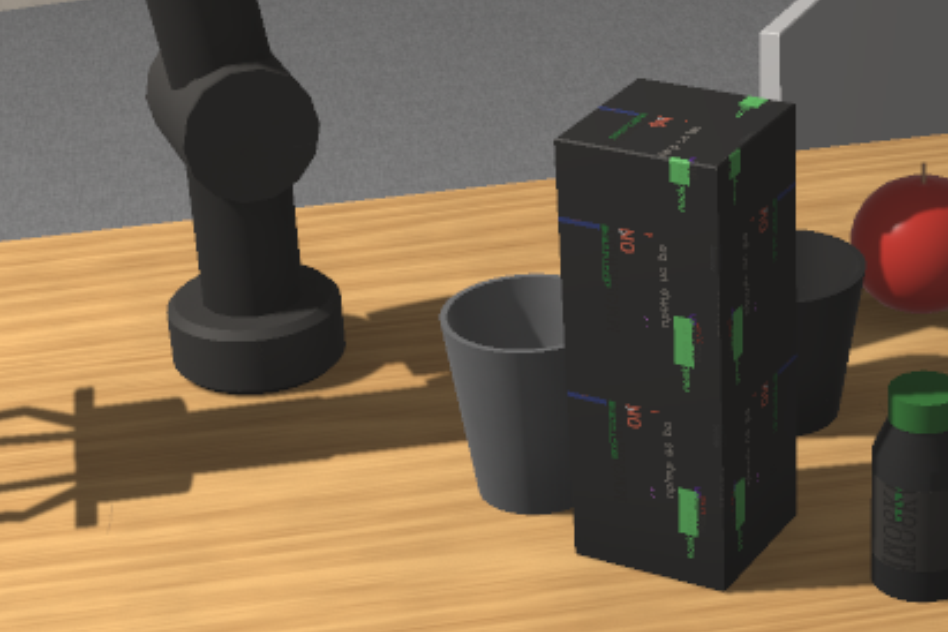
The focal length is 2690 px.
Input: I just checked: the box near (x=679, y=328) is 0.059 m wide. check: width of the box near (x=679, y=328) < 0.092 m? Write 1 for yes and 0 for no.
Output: 1
